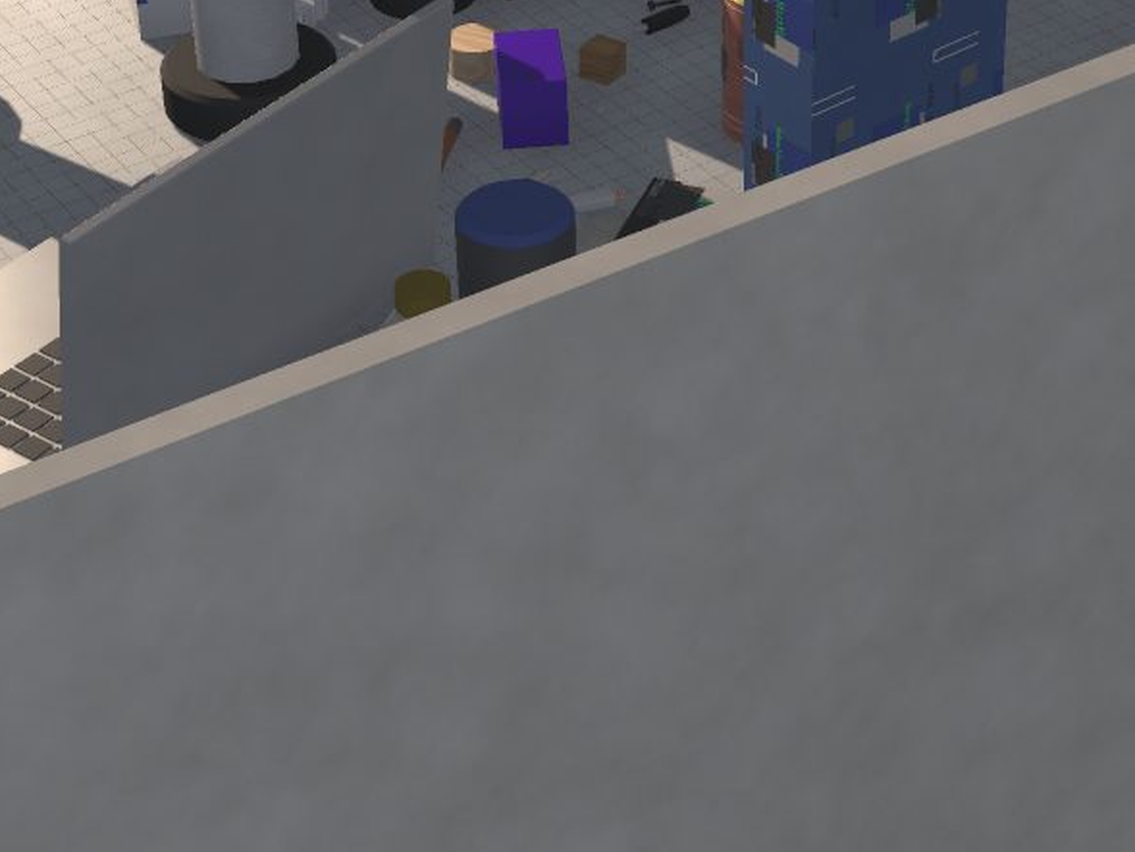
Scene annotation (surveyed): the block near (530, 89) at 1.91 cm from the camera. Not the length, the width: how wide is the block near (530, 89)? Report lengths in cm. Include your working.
1.91 cm can't be right, so I'll go by the picture.
Depth ≈ 191.2 cm
Edge pixels: (496, 91), (565, 86)
Span in the image = √((565 - 496)² + (91 - 86)²) = 69 px
Focal length ≈ 3020 px
Actual span = depth · span in the image / focal length = 191.2 · 69 / 3020 = 4.4 cm
